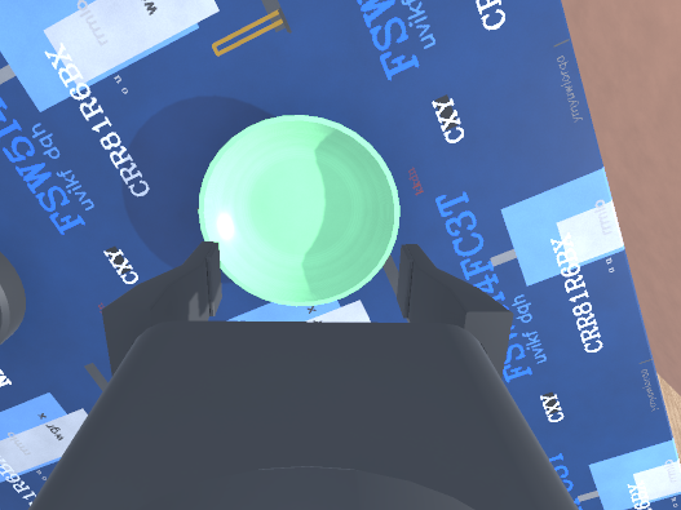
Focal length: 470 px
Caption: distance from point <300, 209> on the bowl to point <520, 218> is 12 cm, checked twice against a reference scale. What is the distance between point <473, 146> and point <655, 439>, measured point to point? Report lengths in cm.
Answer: Approx. 23.8 cm
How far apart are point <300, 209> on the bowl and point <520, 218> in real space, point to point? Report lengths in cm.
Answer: 12 cm
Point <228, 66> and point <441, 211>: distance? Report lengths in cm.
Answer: Approx. 13.4 cm
